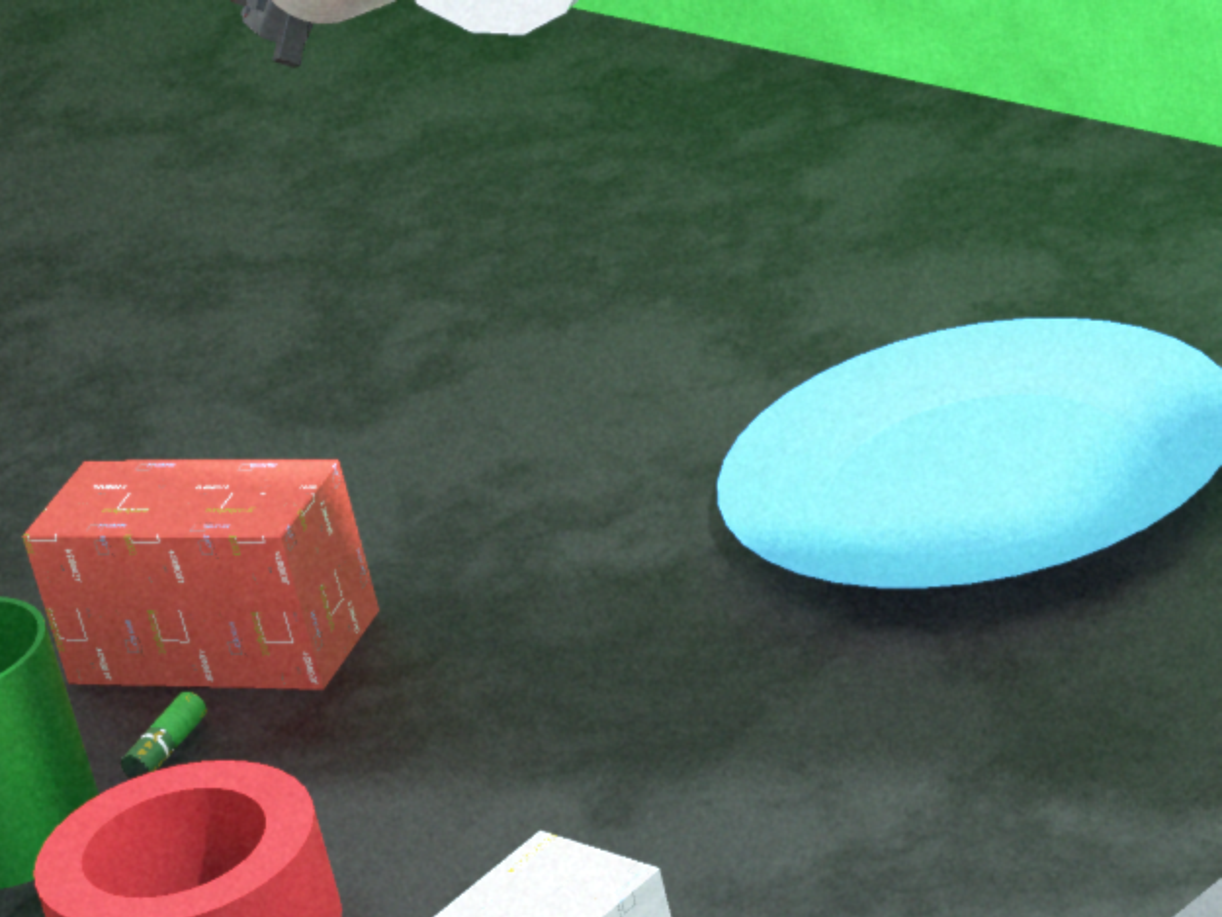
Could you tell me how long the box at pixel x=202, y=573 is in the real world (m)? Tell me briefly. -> close to 0.15 meters
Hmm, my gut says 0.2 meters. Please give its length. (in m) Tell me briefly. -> It's about 0.15 meters long.
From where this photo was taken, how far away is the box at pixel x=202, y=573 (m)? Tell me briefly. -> Its depth is about 1.99 meters.
